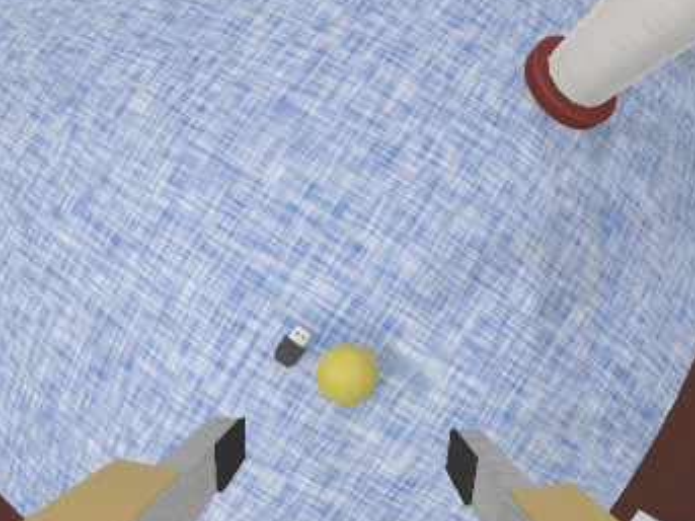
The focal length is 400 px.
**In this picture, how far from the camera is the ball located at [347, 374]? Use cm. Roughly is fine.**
around 24cm

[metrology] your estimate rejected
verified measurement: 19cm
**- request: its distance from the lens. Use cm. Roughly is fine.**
19cm

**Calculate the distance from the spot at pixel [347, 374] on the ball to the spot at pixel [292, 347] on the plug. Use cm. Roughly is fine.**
around 4cm

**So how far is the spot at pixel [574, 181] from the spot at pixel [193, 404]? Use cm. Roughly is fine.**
around 28cm

